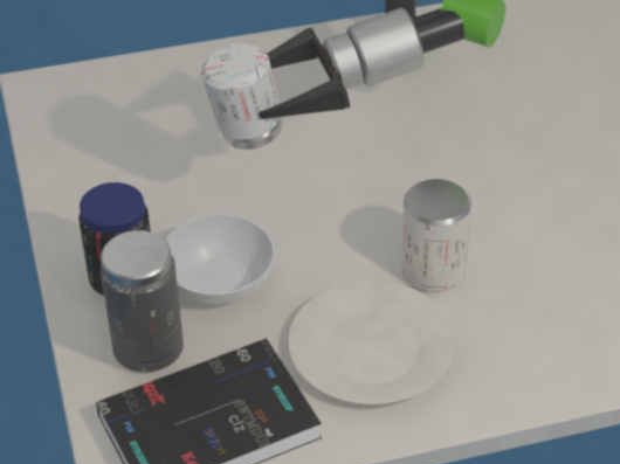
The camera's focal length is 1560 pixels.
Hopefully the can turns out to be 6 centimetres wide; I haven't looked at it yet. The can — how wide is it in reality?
~7 centimetres

